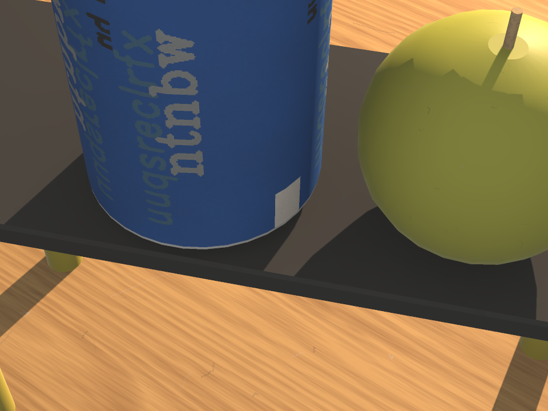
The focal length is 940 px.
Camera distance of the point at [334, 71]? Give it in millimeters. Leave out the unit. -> 298
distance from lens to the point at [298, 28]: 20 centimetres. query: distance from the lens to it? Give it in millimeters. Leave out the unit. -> 200
